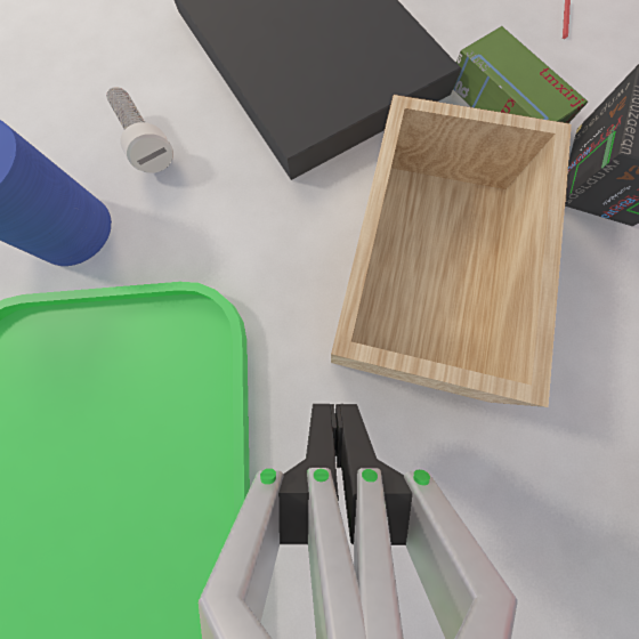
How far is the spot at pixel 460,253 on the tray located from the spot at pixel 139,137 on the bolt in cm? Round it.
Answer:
22
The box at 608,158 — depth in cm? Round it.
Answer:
17
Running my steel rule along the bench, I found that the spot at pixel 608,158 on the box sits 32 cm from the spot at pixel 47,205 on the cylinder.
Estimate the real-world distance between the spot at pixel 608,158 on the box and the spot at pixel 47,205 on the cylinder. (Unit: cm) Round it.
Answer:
32
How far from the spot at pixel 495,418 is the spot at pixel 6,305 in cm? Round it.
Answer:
31
